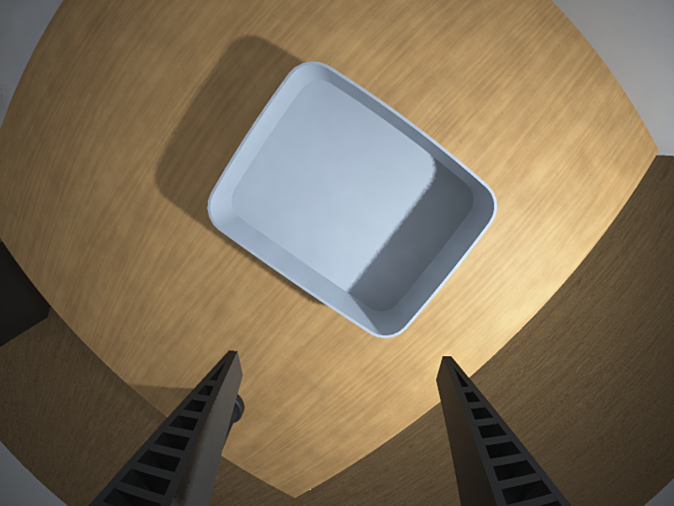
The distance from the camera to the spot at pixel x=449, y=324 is 0.529m.
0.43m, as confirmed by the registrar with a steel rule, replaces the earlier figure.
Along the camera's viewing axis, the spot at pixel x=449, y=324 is 0.43m out.
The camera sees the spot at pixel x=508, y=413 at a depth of 1.092m.
